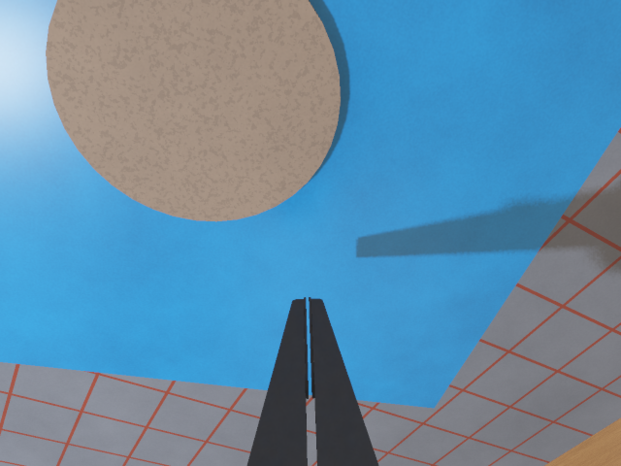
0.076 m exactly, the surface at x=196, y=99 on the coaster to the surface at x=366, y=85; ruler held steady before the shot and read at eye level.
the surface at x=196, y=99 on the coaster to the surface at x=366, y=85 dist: 0.076 m
